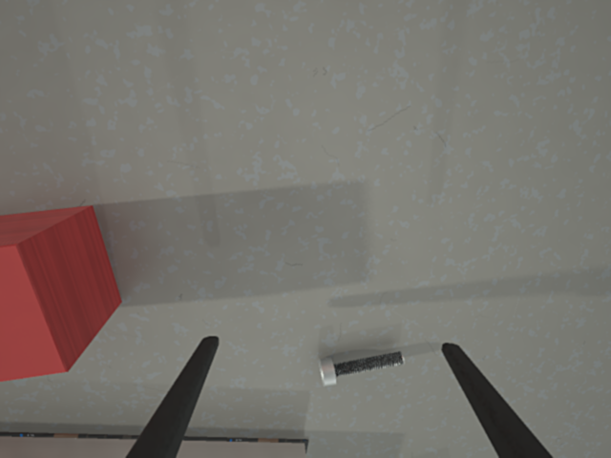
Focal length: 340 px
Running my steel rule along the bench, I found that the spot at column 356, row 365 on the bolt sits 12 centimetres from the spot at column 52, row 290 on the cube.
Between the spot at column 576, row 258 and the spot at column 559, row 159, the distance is 5 centimetres.
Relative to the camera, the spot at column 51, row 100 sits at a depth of 11 centimetres.
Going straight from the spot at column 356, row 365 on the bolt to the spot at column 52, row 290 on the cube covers 12 centimetres.
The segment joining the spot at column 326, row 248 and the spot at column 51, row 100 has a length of 11 centimetres.
